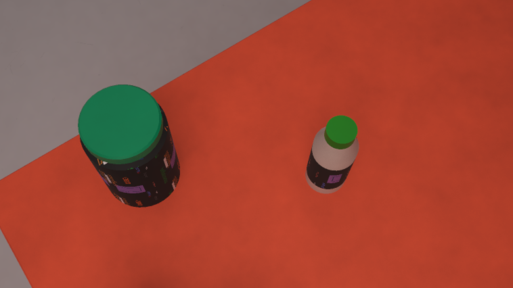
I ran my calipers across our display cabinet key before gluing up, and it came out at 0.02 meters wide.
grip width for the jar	0.08 meters
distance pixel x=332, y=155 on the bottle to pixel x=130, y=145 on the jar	0.19 meters
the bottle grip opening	0.04 meters
